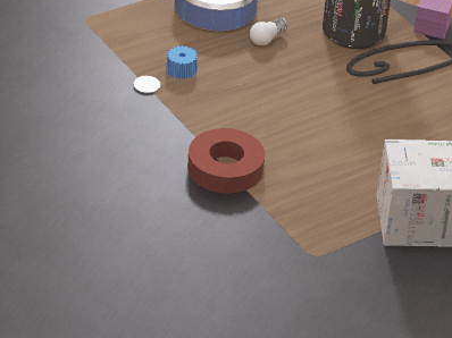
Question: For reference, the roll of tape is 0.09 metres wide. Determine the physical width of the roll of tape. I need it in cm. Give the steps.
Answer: Physical size = 9.0 cm, as given
No estimate is needed, so the answer is 9.0 cm.
